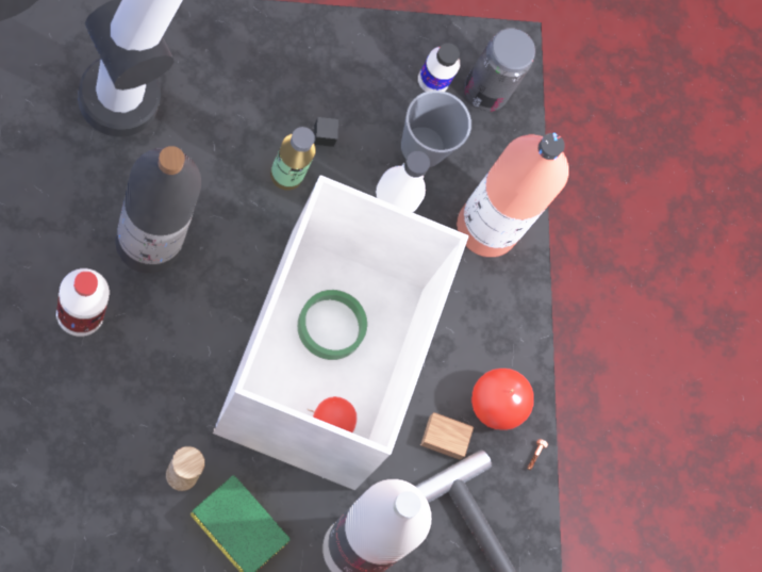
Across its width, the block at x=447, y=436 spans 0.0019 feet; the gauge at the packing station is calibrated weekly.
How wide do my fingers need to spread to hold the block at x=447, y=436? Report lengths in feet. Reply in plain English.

It looks closer to 0.2 feet, so I'd double-check that 0.0019 feet.

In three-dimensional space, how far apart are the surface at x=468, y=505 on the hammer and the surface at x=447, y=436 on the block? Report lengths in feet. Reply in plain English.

It comes to 0.3 feet.

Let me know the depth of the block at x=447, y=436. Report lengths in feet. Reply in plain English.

Somewhere near 8.1 feet.

